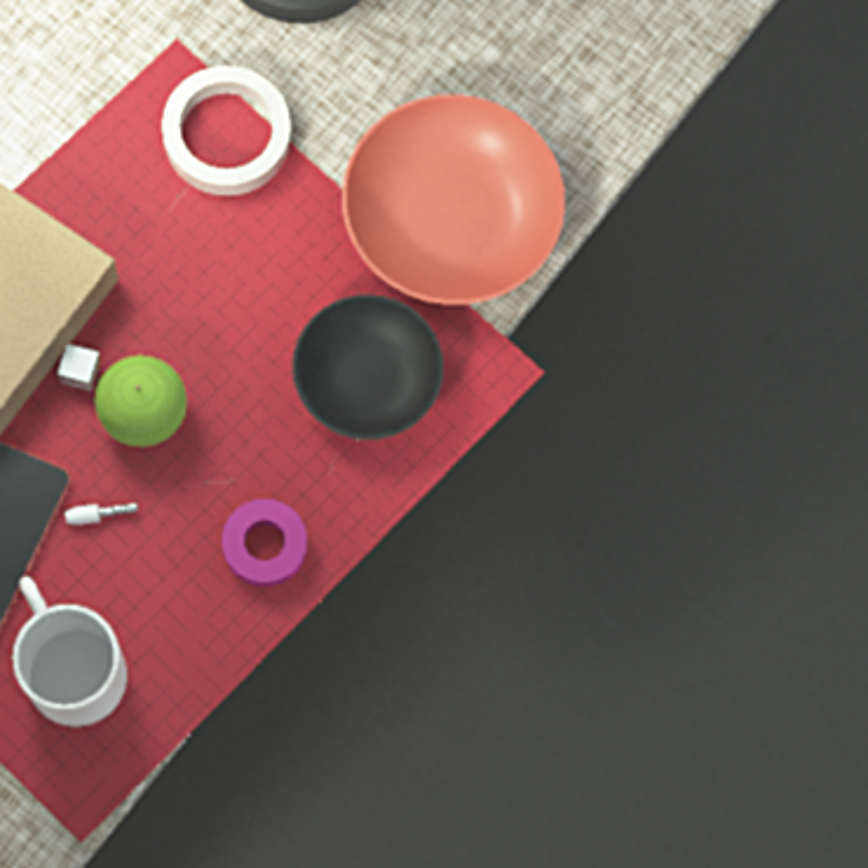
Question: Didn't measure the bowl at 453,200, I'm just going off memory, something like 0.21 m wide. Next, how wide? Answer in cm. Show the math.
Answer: Distance from the camera: about 180.0 cm
Endpoints: (354, 150), (549, 247)
Apparent span = sqrt((549 - 354)^2 + (247 - 150)^2) = 218 px
Focal length: about 2270 px
Actual span = distance from the camera * apparent span / focal length = 180.0 * 218 / 2270 = 17.3 cm
